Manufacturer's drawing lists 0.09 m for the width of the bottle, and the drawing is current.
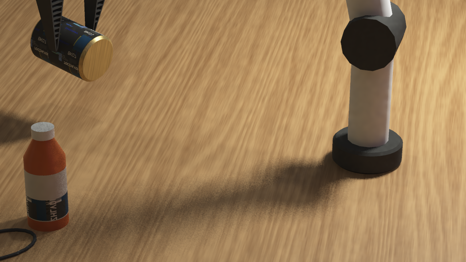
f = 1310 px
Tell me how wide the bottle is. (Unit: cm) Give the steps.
Real size = 9.0 cm (given)
No estimate is needed, so the answer is 9.0 cm.
